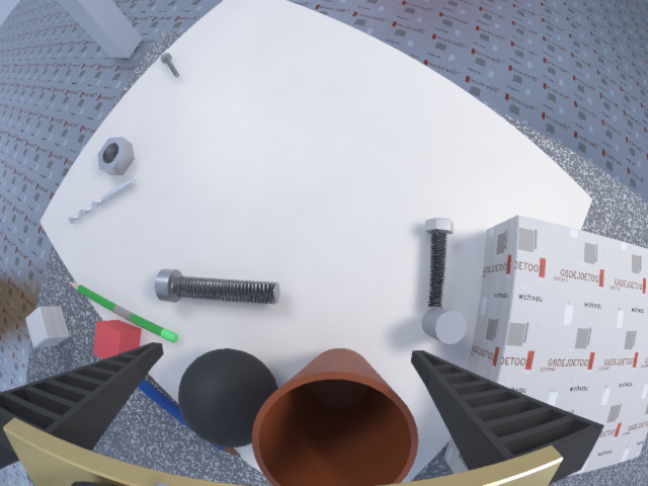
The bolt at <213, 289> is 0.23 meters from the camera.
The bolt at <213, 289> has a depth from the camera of 0.23 meters.
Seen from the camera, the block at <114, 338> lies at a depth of 0.22 meters.
